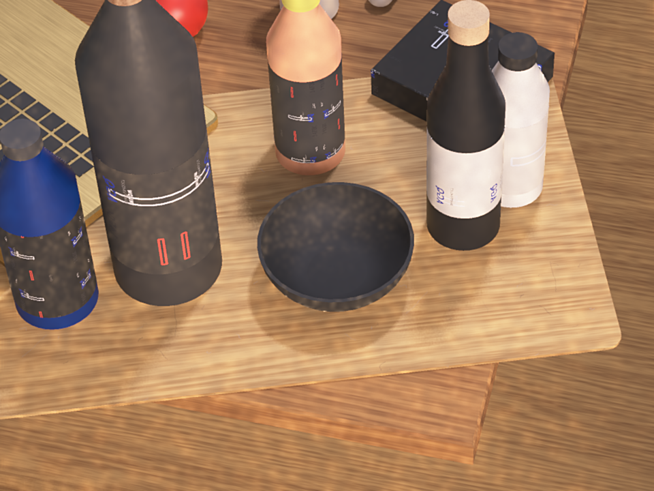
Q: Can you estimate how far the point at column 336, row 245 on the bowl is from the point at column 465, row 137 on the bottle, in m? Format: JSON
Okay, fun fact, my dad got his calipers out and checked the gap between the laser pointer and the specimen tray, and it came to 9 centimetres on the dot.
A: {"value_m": 0.16}
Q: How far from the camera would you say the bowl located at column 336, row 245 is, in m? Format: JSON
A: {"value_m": 1.58}
